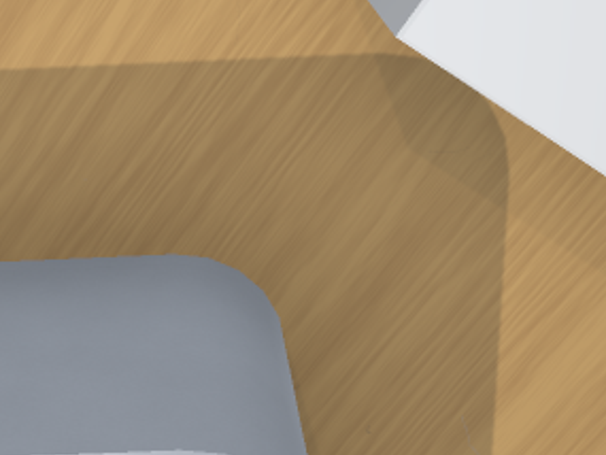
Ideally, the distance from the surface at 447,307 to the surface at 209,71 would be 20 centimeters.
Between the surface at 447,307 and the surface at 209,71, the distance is 8.7 centimeters.
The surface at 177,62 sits 27.2 centimeters from the camera.
